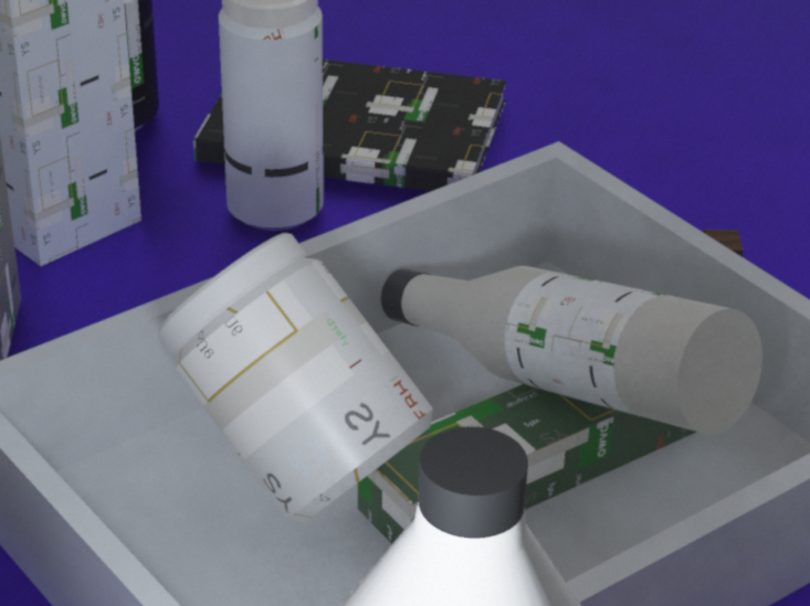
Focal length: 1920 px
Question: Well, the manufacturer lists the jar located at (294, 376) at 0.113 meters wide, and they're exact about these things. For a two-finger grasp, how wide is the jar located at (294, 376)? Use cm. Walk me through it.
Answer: Actual size = 11.3 cm (from the question)
There's nothing to calculate: the width is 11.3 cm.
